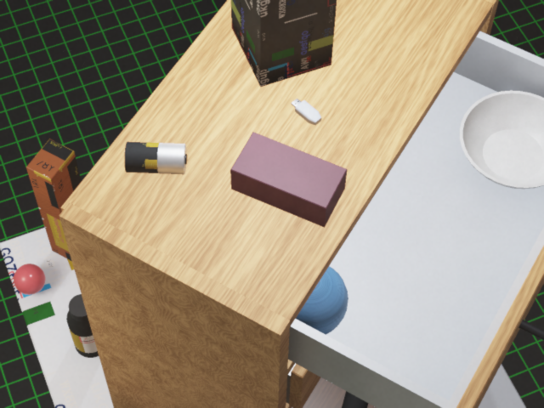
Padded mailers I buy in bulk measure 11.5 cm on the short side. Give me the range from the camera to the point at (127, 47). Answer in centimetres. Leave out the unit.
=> 264.4
